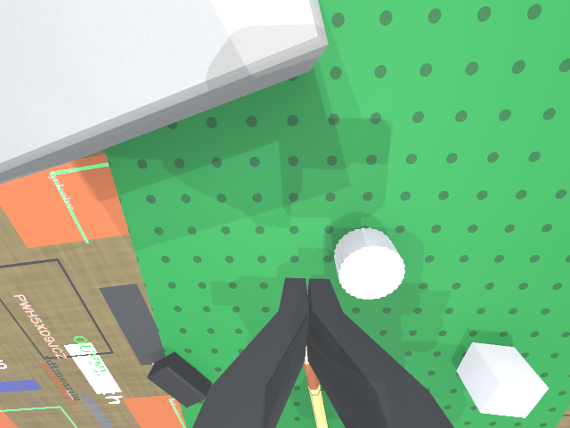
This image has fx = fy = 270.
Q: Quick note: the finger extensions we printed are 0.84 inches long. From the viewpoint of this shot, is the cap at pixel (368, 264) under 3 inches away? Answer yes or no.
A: no
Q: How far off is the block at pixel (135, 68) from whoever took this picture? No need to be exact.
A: 2 inches
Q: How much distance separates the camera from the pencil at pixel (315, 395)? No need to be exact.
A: 7 inches
